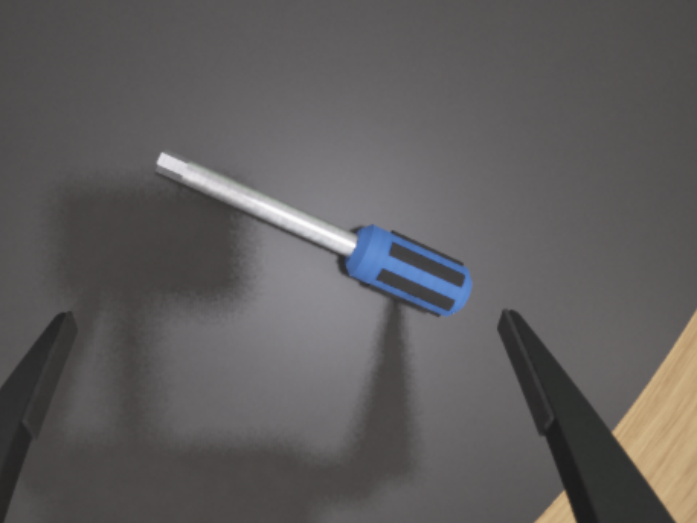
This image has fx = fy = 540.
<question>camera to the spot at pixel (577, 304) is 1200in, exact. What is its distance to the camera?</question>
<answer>It looks closer to 8.1in, so I'd double-check that 1200in.</answer>
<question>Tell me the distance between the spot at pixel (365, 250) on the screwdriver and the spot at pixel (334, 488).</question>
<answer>3.5in</answer>
